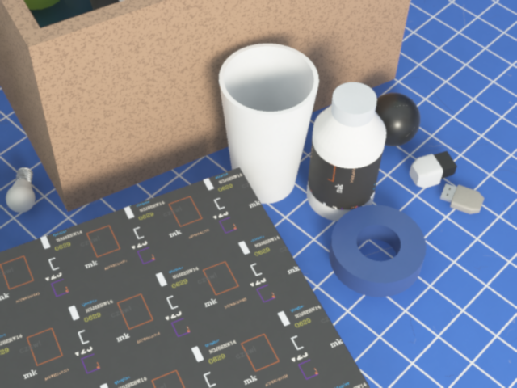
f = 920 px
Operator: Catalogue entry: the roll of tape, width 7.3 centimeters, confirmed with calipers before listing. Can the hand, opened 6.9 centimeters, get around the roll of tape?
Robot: no
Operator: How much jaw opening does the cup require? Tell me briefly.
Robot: 6.6 centimeters
